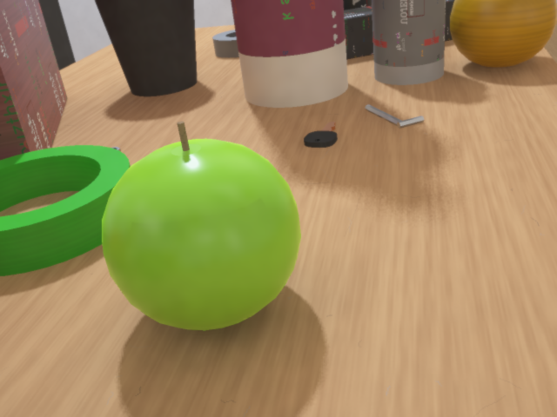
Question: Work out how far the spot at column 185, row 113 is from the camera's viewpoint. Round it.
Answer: 47 cm

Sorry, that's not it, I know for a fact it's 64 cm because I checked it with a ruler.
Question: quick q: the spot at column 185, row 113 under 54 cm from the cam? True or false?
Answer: False

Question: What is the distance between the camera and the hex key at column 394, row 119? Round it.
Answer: 53 cm

